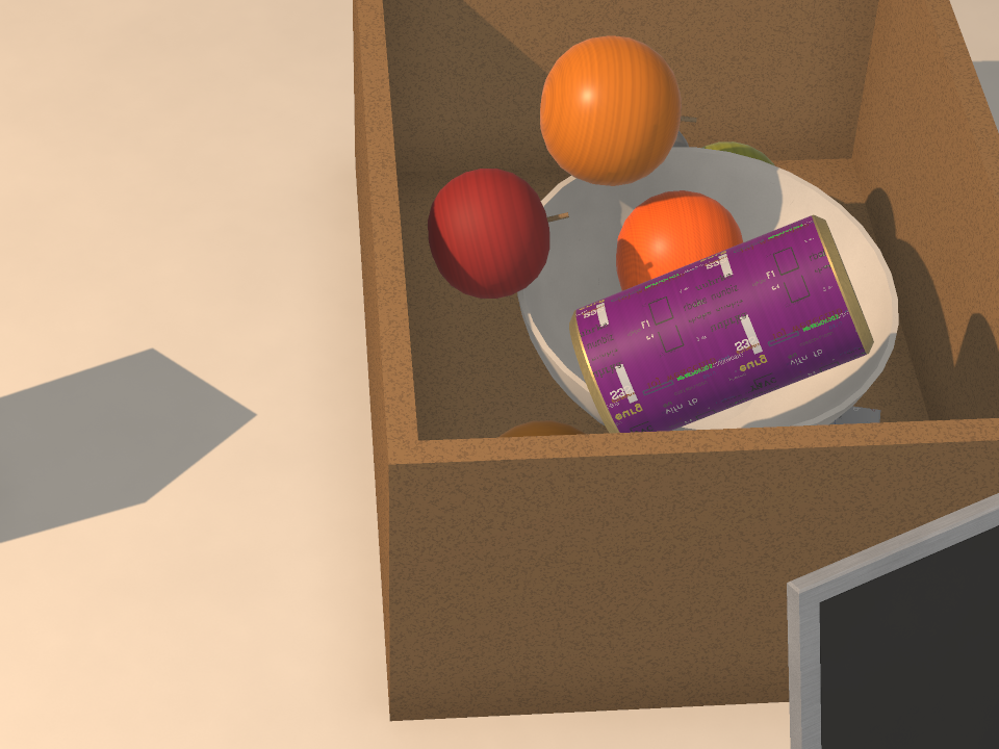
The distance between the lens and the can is 40.2 in.
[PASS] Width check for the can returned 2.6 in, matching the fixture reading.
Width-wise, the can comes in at 2.6 in.
